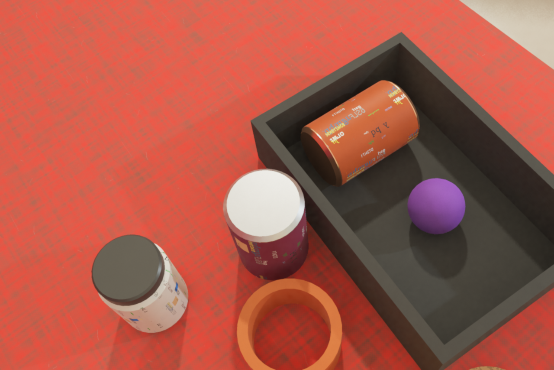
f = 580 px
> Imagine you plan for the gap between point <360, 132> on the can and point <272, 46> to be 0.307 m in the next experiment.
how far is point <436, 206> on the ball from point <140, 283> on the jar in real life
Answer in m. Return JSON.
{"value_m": 0.288}
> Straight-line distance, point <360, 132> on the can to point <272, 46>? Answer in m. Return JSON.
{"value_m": 0.223}
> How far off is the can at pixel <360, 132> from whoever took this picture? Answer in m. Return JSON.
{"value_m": 0.591}
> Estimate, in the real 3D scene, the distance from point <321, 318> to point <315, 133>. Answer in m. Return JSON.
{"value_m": 0.186}
